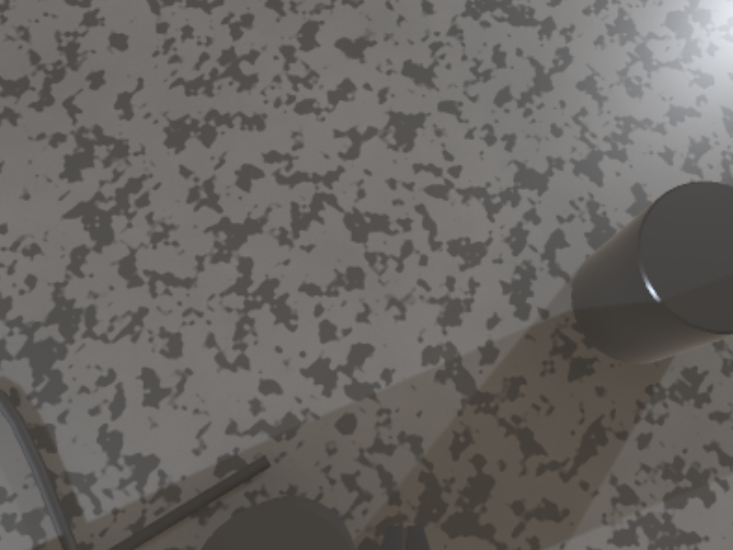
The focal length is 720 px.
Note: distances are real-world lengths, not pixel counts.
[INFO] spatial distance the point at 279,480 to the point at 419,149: 0.139 m
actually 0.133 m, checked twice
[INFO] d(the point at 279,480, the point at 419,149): 0.133 m
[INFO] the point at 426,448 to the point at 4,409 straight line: 0.143 m
